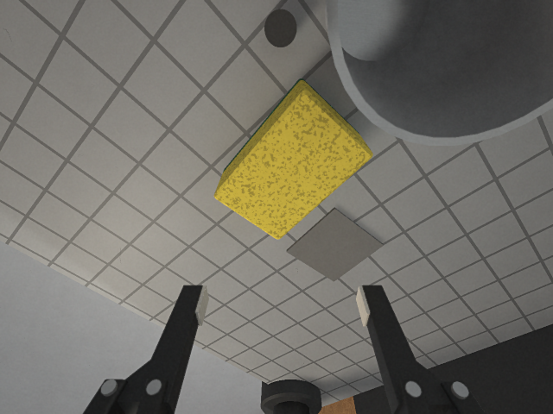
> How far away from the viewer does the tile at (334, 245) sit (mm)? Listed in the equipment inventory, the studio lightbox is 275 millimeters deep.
258 millimeters
